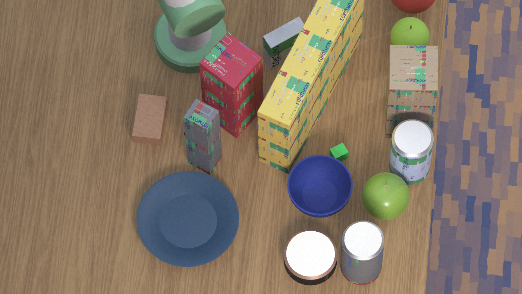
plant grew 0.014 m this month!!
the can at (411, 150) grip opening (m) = 0.06
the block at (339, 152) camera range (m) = 3.99
